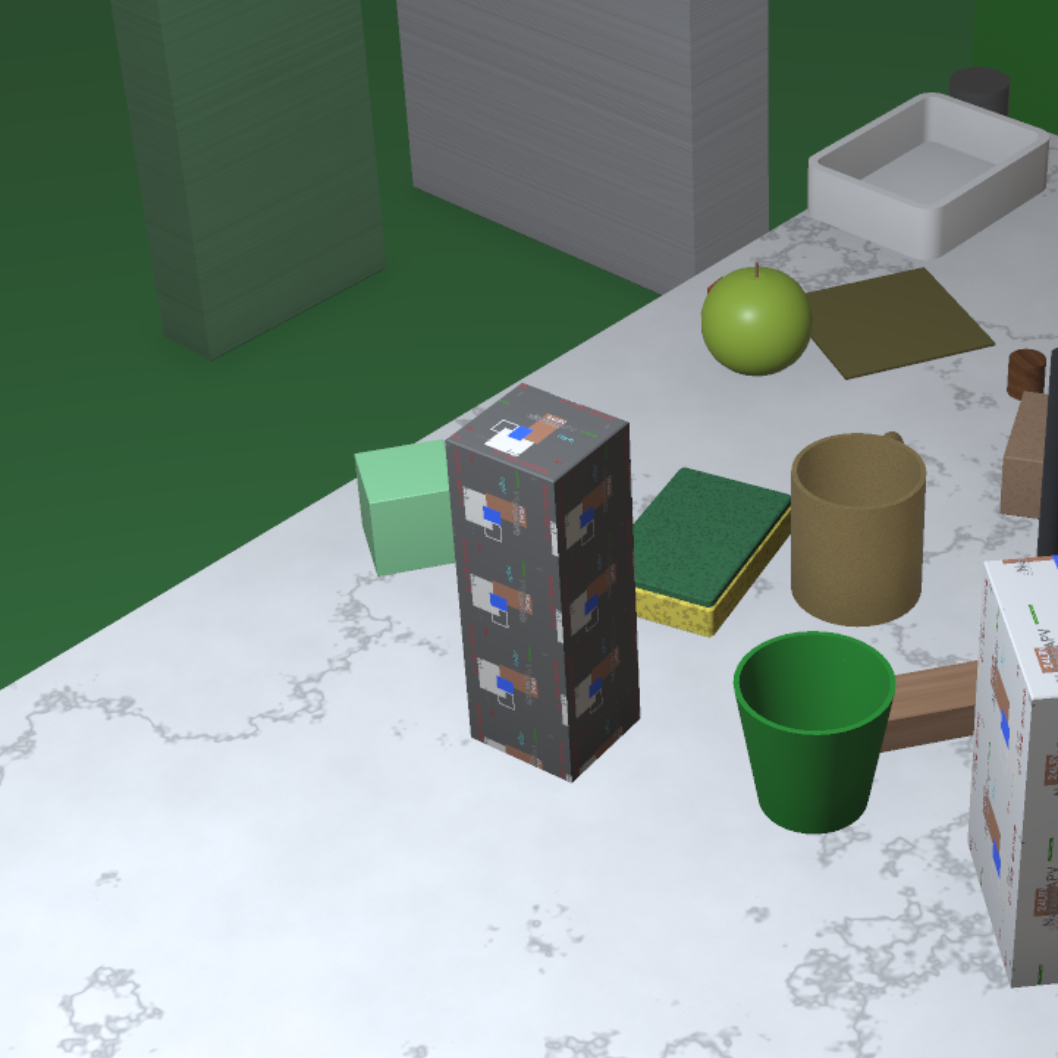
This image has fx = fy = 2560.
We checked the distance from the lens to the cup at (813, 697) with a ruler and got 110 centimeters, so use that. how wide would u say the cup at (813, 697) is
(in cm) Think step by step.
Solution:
Distance from the camera = 110.0 cm (given)
Edge pixels: (739, 713), (879, 748)
Apparent size = √((879 - 739)² + (748 - 713)²) = 144 px
Actual size = distance from the camera × apparent size / focal length = 110.0 × 144 / 2560 = 6.2 cm
